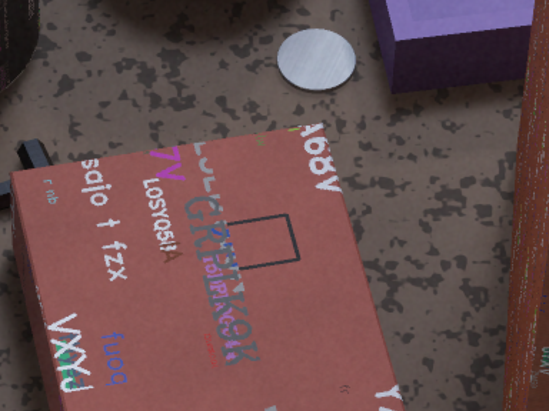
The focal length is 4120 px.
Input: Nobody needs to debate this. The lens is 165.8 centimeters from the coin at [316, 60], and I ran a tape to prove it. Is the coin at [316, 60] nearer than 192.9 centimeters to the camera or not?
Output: yes
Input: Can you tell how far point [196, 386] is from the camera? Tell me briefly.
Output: Seen from the camera, point [196, 386] lies at a depth of 150.6 centimeters.
